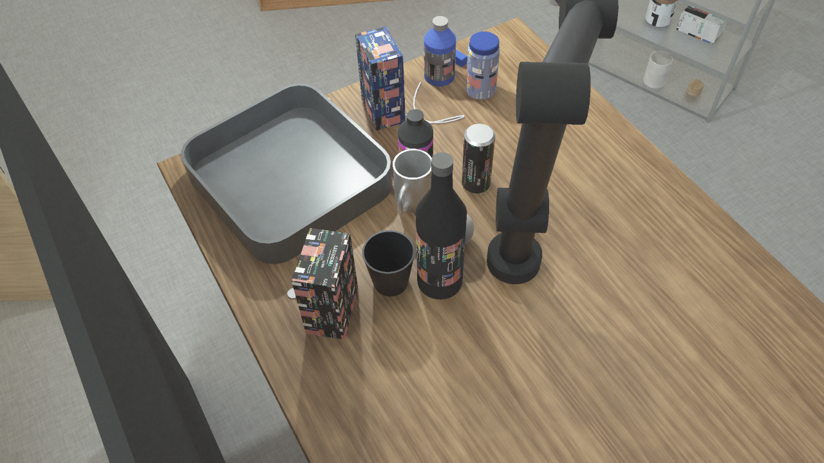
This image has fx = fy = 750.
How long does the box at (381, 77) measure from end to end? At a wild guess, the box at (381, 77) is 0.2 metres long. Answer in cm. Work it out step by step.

Distance from the camera: about 142.3 cm
Opposite edges: (377, 28), (387, 127)
Apparent size = sqrt((387 - 377)^2 + (127 - 28)^2) = 100 px
Physical size = distance from the camera * apparent size / focal length = 142.3 * 100 / 750 = 19.0 cm
